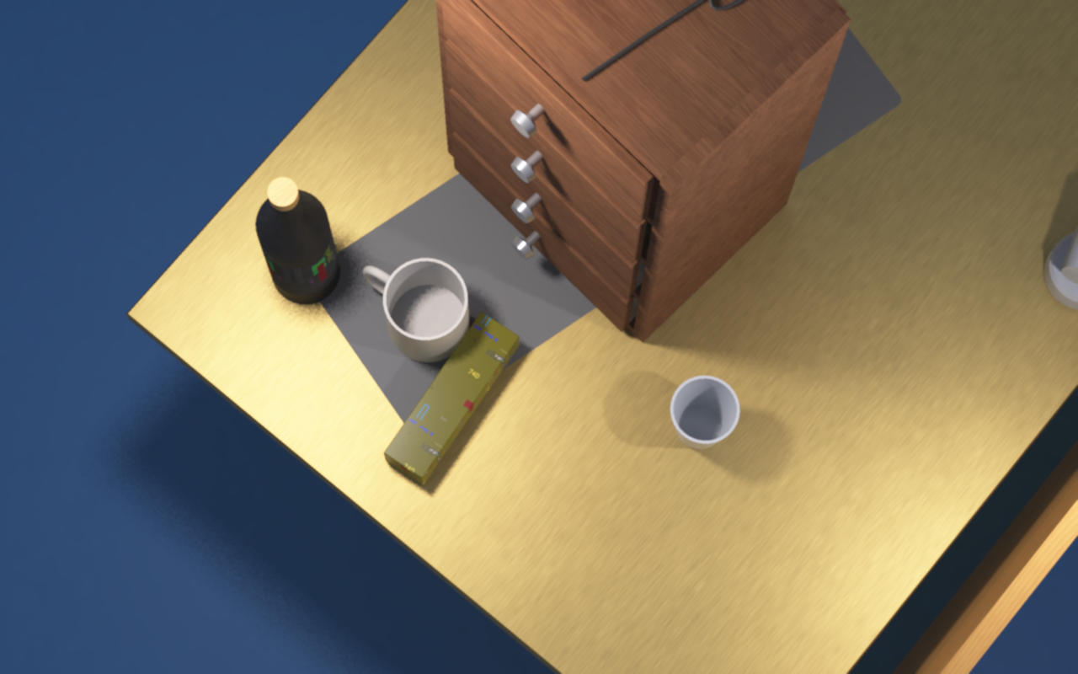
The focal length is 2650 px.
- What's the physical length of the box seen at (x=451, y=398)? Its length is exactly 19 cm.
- 19 cm.
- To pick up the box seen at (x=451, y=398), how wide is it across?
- 5 cm wide.
